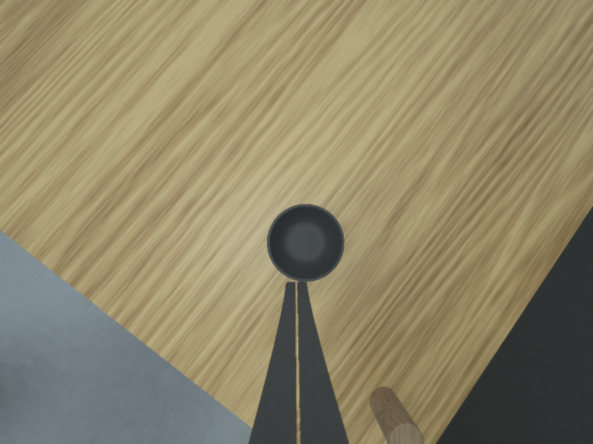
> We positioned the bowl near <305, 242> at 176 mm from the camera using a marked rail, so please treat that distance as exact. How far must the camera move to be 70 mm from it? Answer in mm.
That comes to 106 mm.
